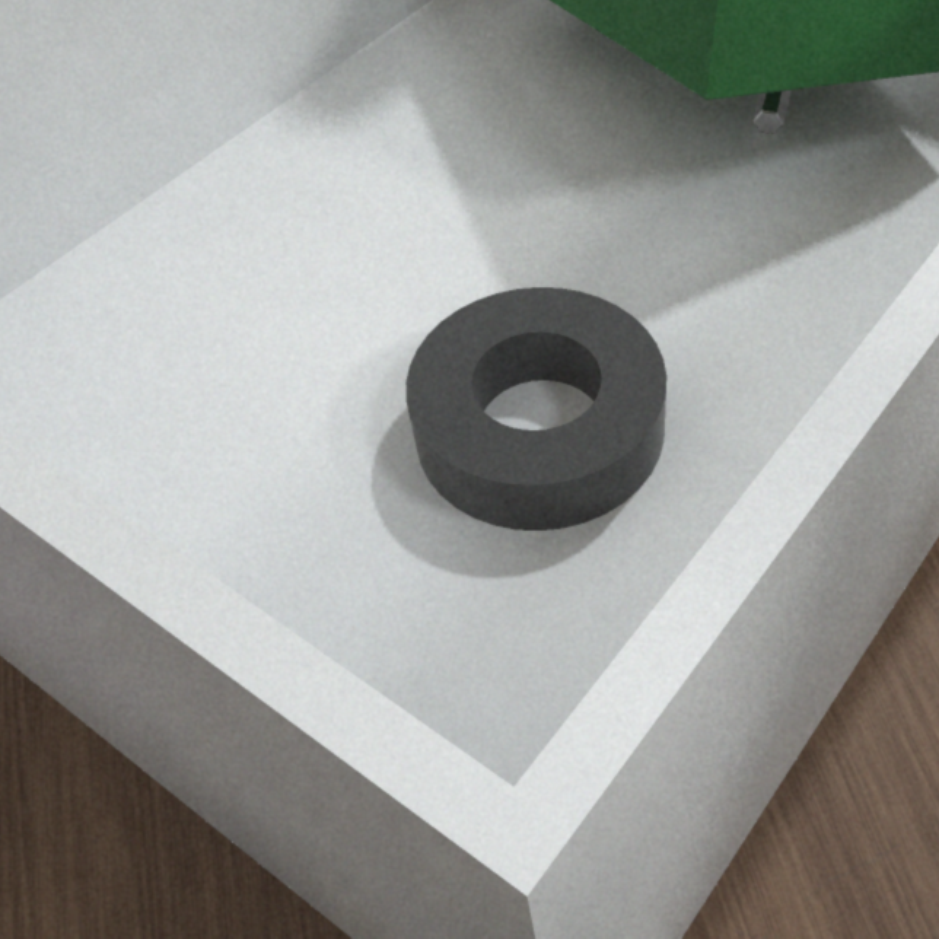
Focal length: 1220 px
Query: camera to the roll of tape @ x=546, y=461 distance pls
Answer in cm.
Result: Somewhere near 28.5 centimetres.
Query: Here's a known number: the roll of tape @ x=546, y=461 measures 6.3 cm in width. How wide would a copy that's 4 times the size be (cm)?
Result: Going by the figure you gave, it's 25.2 centimetres.
